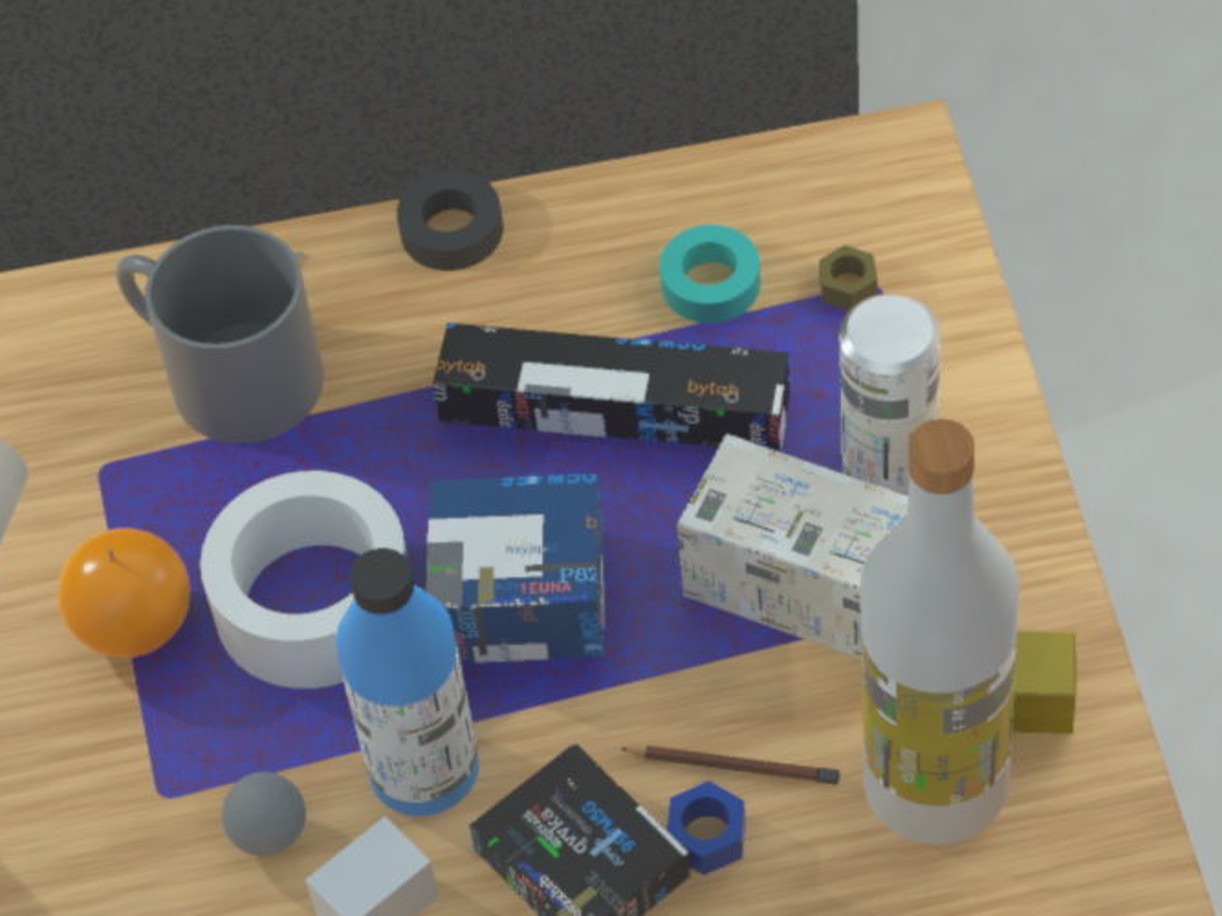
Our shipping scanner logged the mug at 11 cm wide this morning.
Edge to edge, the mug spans 11 cm.
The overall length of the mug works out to 16 cm.
